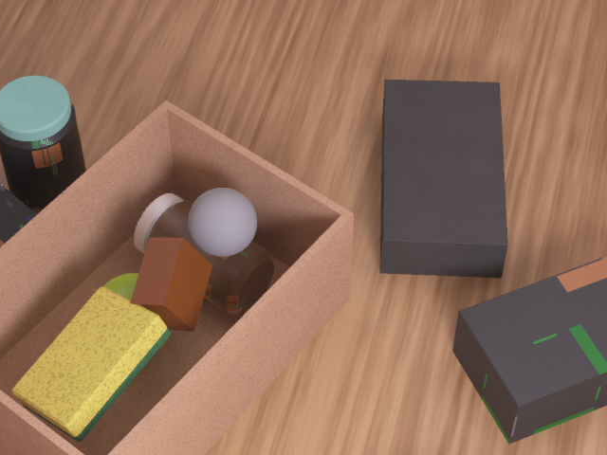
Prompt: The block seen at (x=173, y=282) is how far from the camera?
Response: 111.8 cm

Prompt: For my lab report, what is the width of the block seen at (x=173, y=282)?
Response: 5.6 cm

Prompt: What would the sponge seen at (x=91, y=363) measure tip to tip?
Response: 11.3 cm

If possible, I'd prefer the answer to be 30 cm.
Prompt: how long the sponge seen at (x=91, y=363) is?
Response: 11.3 cm

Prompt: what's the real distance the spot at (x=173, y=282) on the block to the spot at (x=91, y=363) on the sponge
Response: 8.9 cm

